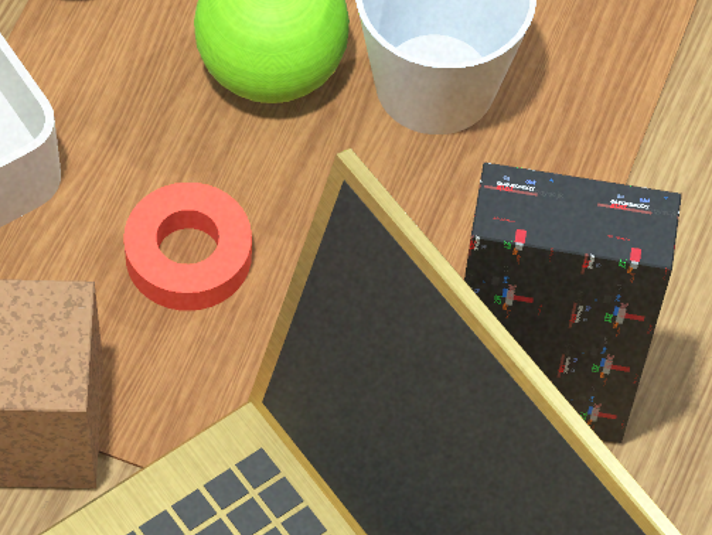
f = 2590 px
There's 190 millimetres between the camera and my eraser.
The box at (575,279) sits 1158 millimetres from the camera.
